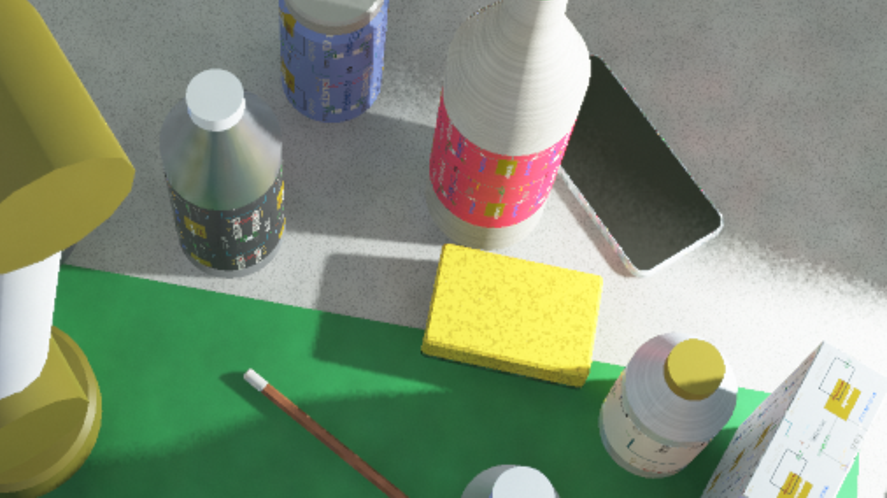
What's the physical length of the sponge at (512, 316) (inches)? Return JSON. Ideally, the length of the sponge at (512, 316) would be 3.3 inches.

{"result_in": 3.9}

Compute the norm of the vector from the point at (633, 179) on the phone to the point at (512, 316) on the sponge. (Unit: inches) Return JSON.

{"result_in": 5.2}

